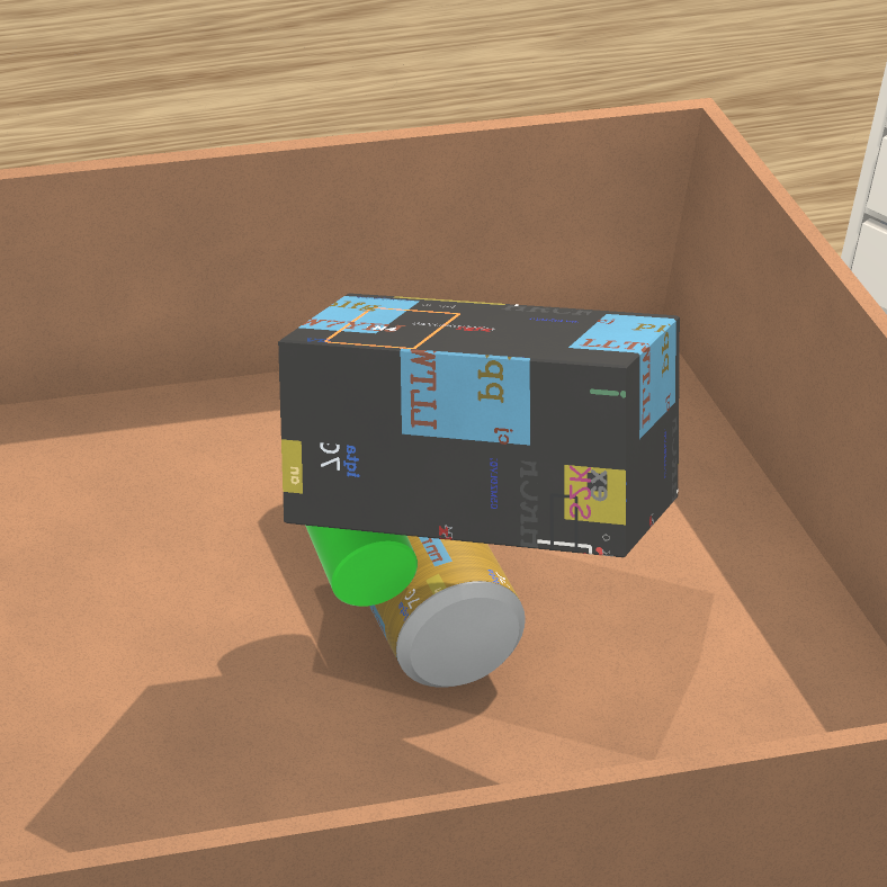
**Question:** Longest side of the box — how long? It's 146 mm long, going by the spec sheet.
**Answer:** 146 mm

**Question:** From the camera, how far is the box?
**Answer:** Around 1091 mm

